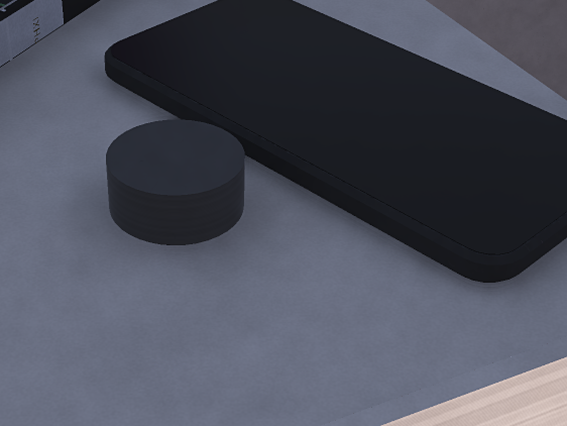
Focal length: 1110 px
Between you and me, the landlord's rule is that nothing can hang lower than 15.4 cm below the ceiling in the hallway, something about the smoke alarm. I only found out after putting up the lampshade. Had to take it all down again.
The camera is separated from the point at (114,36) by 36.3 cm.
